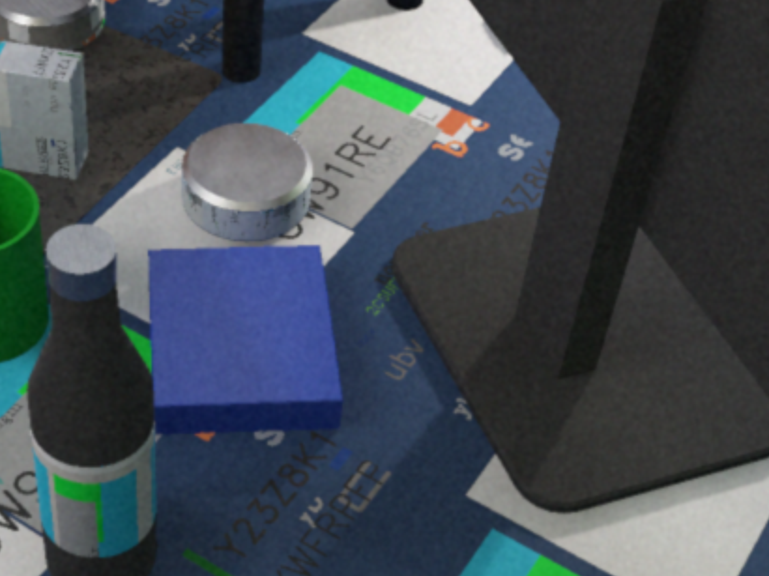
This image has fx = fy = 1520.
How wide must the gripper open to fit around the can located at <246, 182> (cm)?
8.3 centimeters

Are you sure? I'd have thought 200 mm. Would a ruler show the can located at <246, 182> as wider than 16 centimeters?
no

